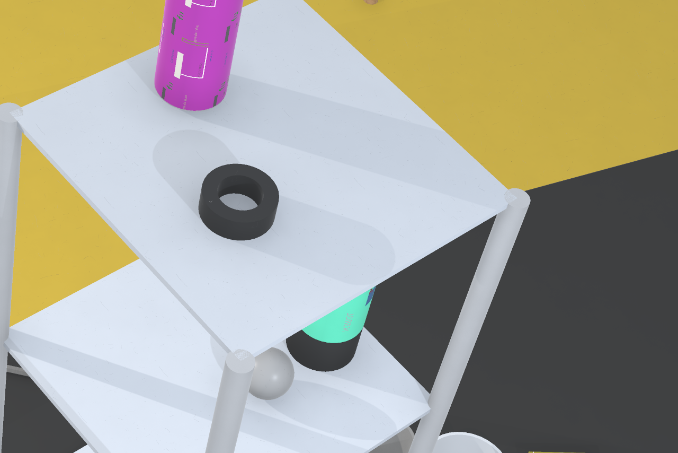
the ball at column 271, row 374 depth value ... 1.4 m.
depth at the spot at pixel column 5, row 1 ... 3.1 m.
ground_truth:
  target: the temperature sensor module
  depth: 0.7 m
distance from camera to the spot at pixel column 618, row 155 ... 3.1 m.
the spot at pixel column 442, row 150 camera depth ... 1.3 m.
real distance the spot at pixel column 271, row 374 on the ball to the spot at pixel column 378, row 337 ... 0.4 m.
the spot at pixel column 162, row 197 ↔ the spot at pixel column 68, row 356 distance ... 0.3 m.
